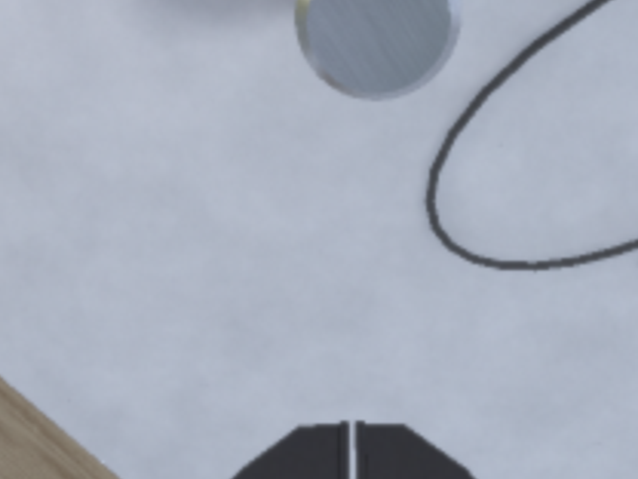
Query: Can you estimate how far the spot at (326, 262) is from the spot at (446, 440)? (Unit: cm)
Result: ~15.8 centimetres.
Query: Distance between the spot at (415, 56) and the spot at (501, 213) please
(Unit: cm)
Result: ~19.5 centimetres.
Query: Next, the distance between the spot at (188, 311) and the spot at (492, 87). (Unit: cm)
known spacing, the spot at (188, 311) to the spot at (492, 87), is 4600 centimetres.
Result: About 21.6 centimetres, going by the photo. Is 4600 centimetres a typo?
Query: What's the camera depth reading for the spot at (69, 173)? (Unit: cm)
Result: ~43.6 centimetres.
